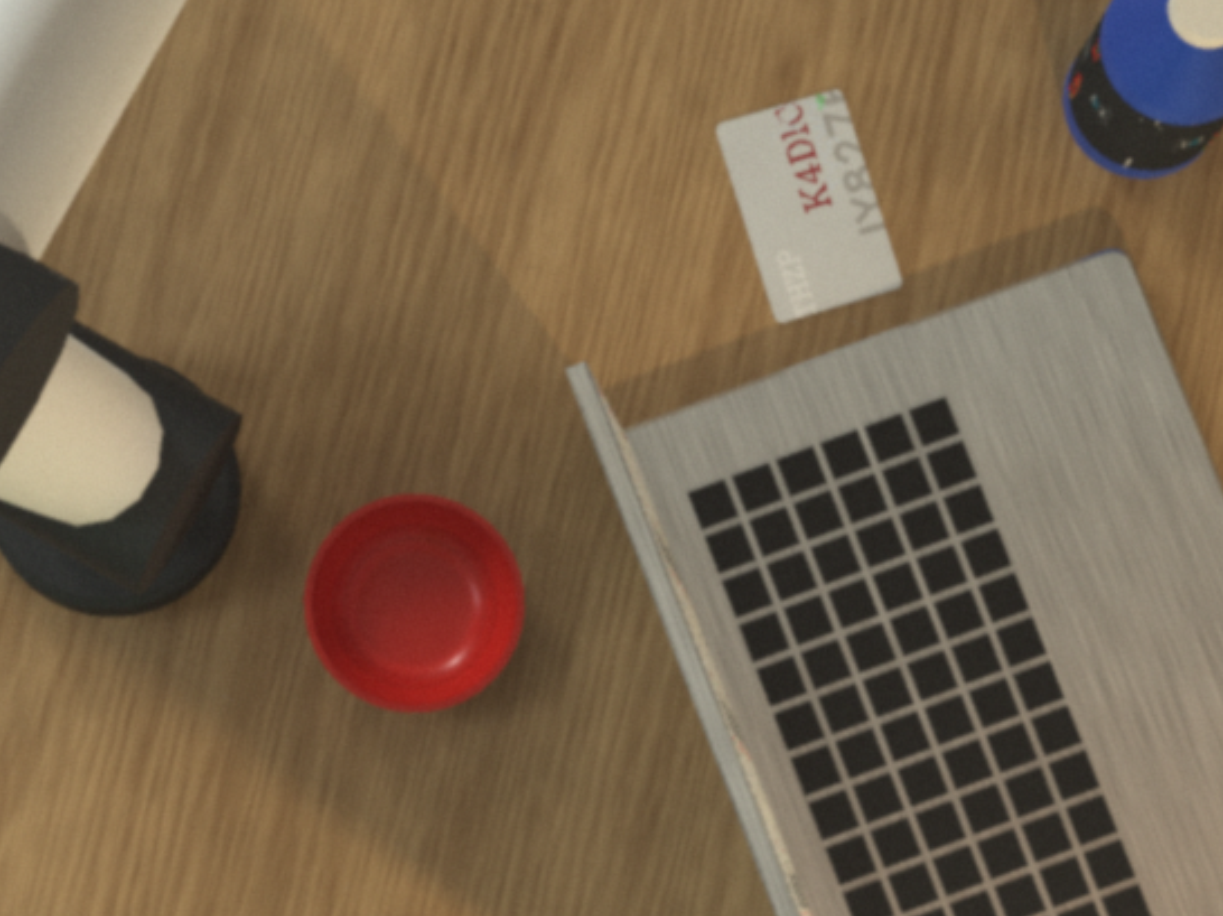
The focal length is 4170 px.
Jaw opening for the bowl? Roughly 0.09 m.
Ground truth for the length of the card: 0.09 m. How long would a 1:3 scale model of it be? 0.03 m.
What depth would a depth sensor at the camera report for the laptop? Roughly 1.74 m.
